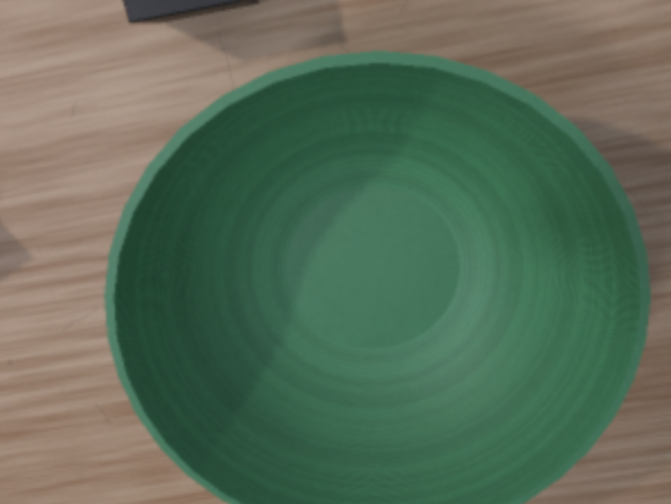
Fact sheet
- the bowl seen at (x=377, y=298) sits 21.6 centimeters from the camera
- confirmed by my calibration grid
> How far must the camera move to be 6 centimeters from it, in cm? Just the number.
15.6
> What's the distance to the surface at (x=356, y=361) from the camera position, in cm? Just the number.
22.3
